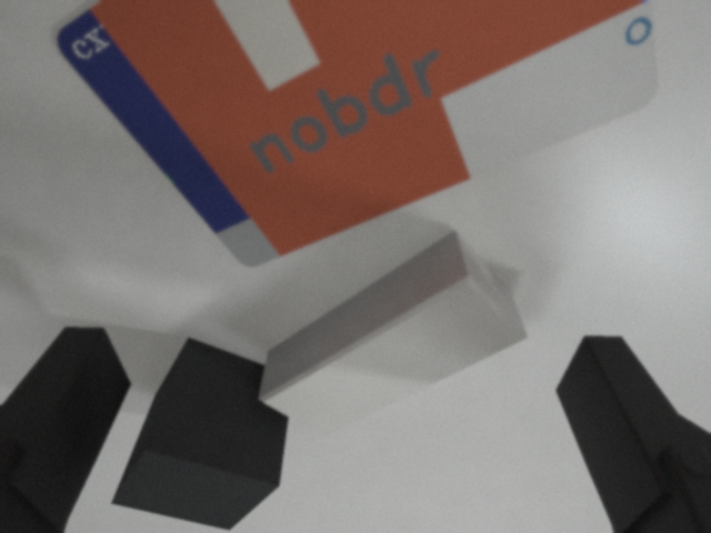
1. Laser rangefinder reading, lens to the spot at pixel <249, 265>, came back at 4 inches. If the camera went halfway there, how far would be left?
2 inches
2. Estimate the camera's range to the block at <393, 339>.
4 inches
